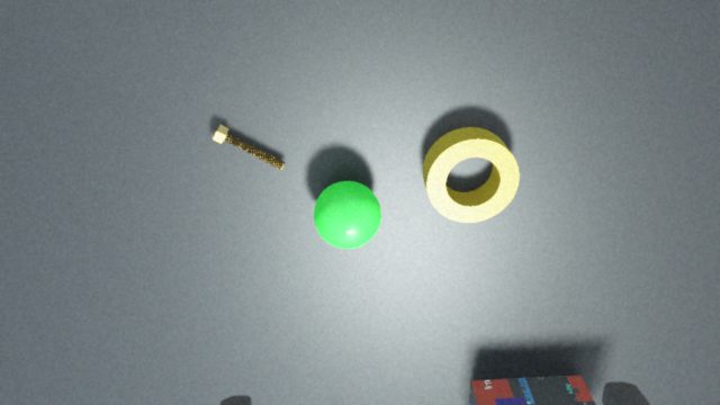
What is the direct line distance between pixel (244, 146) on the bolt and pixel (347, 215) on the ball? 72 millimeters.
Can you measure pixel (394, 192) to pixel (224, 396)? 209 millimeters.
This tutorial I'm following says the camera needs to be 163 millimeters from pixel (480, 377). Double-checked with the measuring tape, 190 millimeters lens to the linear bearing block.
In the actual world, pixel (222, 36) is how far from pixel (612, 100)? 224 millimeters.
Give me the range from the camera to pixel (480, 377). 428 millimeters.
